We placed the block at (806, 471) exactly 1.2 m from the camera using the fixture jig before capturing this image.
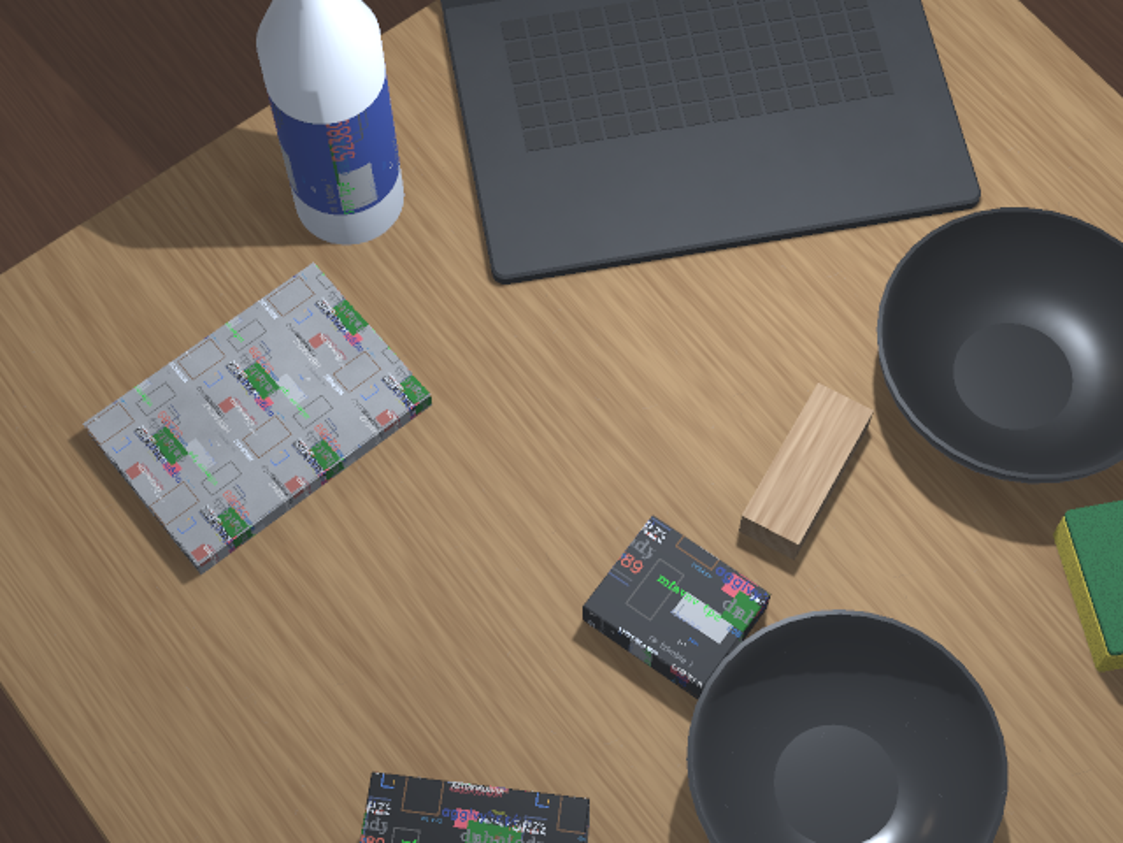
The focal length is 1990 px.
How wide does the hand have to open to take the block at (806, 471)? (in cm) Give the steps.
Distance = 120.0 cm (your figure)
Edges: (777, 454), (834, 486)
Span in the image = √((834 - 777)² + (486 - 454)²) = 65 px
Physical span = distance · span in the image / focal length = 120.0 · 65 / 1990 = 3.9 cm
